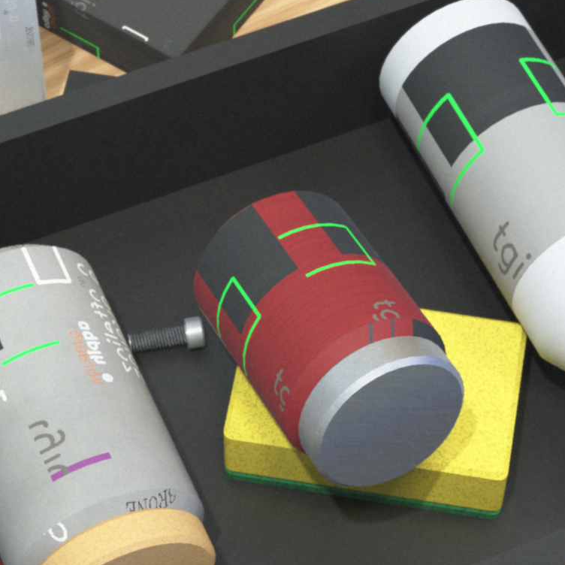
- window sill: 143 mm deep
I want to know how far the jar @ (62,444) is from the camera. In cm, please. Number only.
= 85.5
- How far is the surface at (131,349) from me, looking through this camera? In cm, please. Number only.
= 96
